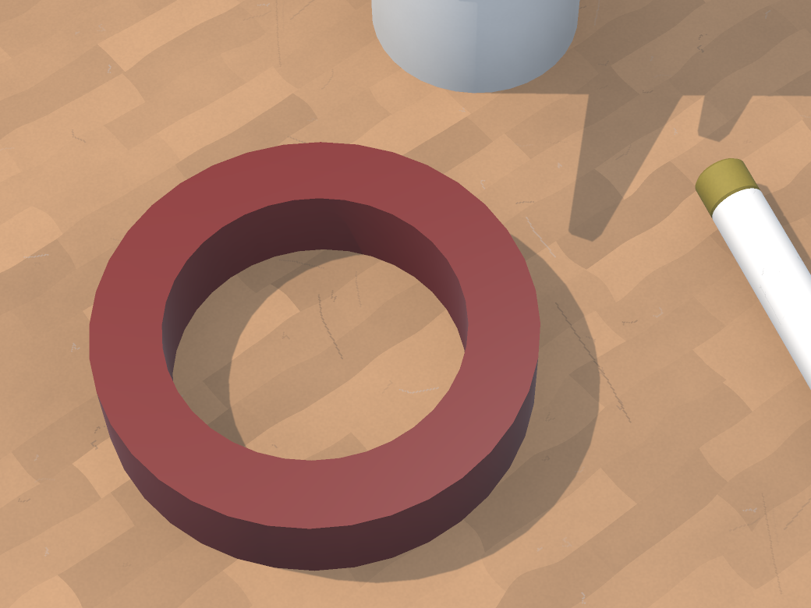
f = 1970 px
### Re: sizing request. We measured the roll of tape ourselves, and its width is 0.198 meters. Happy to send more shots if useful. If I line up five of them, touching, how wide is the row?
0.99 meters

